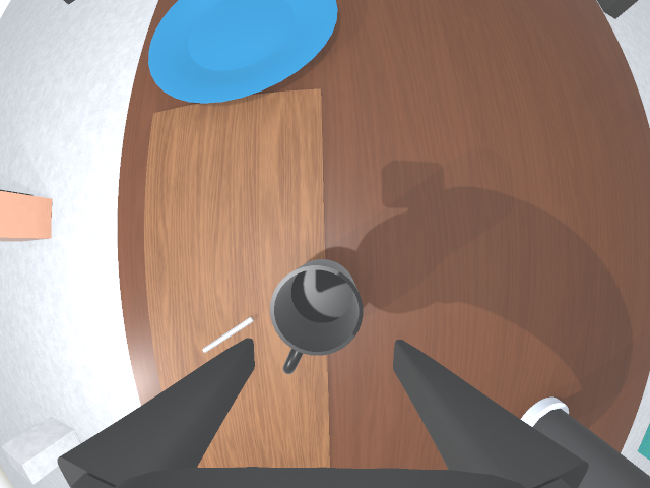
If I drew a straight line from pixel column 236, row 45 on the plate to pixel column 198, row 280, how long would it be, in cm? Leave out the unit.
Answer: 28.4
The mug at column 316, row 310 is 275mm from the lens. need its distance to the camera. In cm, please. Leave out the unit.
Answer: 27.5
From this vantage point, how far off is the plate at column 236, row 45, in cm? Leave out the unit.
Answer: 27.9
